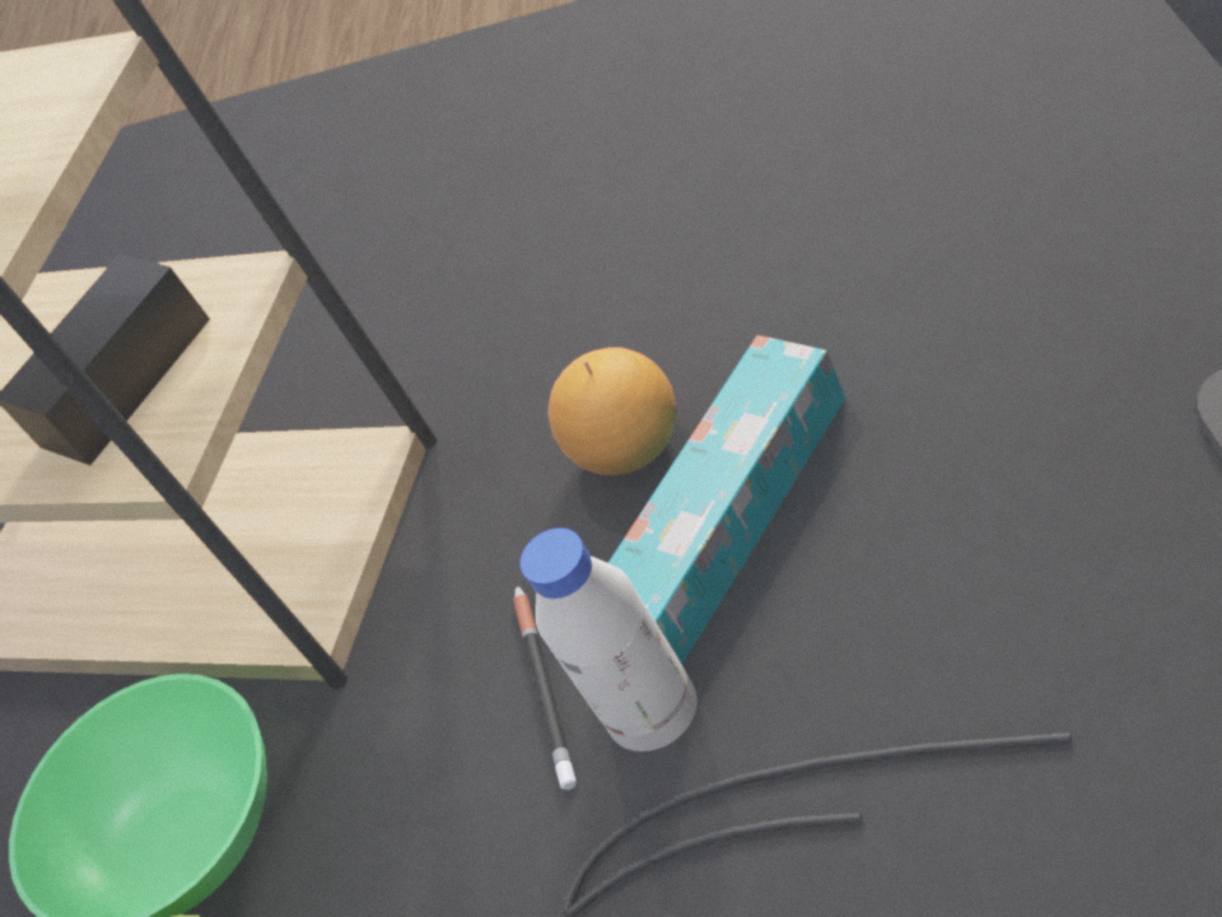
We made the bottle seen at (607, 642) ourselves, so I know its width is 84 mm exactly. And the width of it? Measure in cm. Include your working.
True size = 8.4 cm (your figure)
There's nothing to calculate: the width is 8.4 cm.
